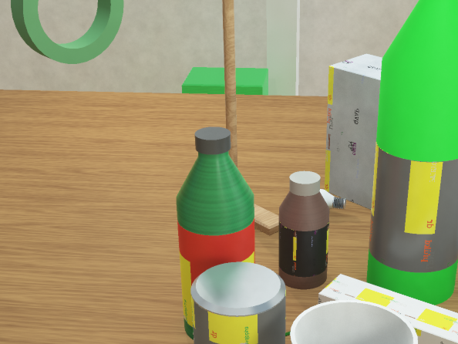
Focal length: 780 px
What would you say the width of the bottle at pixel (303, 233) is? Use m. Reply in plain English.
The true width of the bottle at pixel (303, 233) is 0.049 m.
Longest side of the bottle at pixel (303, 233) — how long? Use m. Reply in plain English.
The longest visible dimension of the bottle at pixel (303, 233) is 0.12 m.
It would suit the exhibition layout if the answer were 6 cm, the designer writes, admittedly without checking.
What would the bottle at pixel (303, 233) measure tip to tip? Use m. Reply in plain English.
Along its longest axis, the bottle at pixel (303, 233) measures 0.12 m.
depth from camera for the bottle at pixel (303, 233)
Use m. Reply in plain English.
The range from the camera to the bottle at pixel (303, 233) is 0.764 m.
